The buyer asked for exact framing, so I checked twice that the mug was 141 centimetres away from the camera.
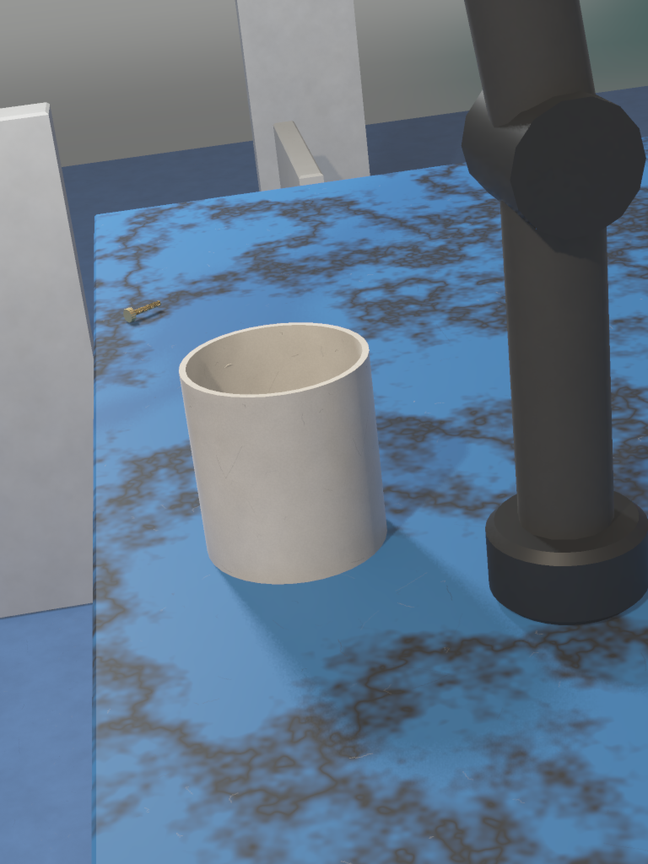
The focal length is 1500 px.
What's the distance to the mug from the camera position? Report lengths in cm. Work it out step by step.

Distance from the camera = 141.0 cm (your figure)
Answer: 141.0 cm
